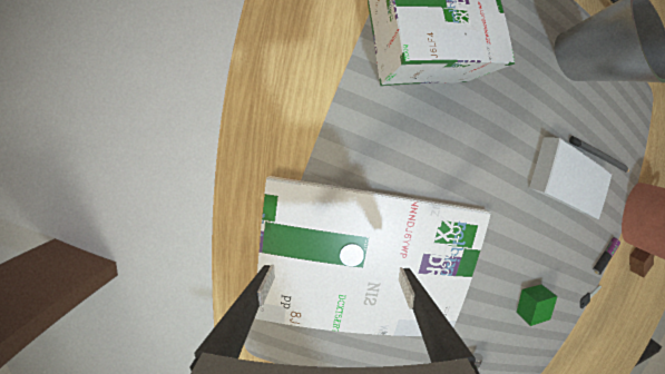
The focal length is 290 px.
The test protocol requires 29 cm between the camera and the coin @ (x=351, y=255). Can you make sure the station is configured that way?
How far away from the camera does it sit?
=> 21.8 cm
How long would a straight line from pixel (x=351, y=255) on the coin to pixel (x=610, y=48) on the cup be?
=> 27.3 cm
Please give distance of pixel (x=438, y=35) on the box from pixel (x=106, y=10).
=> 177.1 cm
